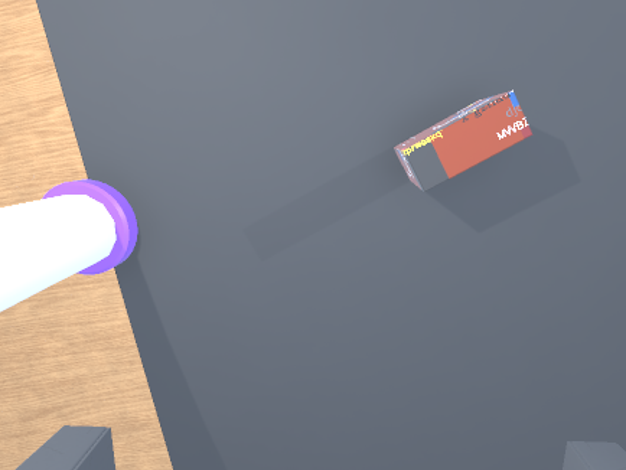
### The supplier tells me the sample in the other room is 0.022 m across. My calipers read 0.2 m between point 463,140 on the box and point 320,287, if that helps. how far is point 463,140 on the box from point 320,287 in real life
0.2 m

